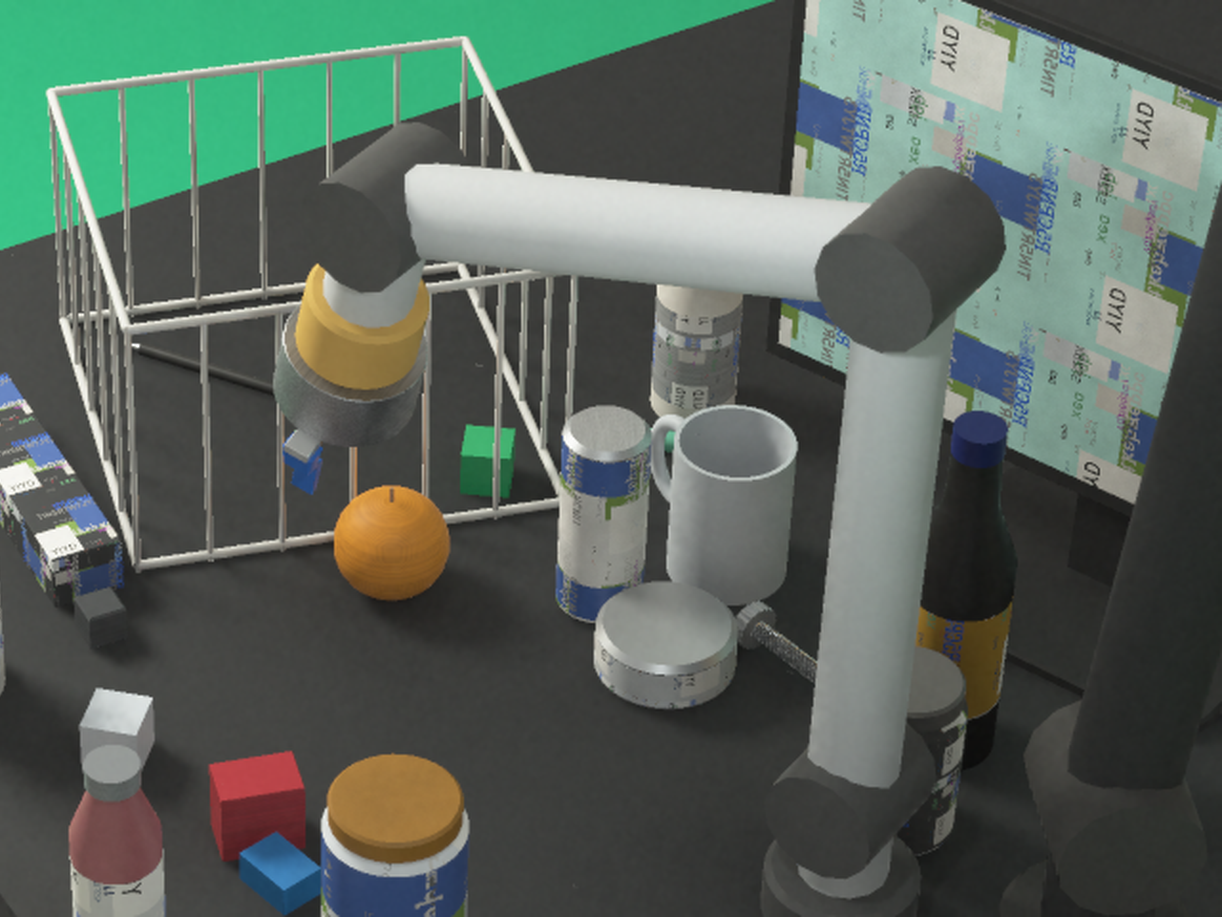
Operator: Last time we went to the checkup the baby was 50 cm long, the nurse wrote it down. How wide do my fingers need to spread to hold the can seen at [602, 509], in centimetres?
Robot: The physical width of the can seen at [602, 509] comes out to 5 cm.
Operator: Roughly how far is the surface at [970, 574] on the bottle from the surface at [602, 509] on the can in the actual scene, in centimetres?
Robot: Going straight from the surface at [970, 574] on the bottle to the surface at [602, 509] on the can covers 24 cm.
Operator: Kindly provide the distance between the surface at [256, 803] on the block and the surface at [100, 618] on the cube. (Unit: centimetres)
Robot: The 3D distance between the surface at [256, 803] on the block and the surface at [100, 618] on the cube comes to 21 cm.
